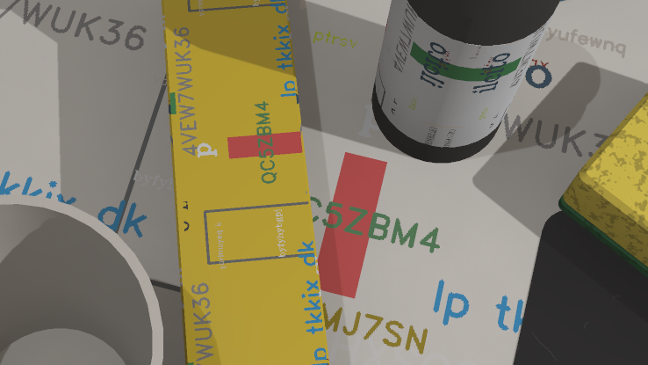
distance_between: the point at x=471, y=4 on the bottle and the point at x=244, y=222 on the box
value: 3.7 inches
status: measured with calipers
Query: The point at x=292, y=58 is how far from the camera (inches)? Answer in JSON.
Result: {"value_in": 13.6}
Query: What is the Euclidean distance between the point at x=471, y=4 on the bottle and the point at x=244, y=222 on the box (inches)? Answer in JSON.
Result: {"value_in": 3.7}
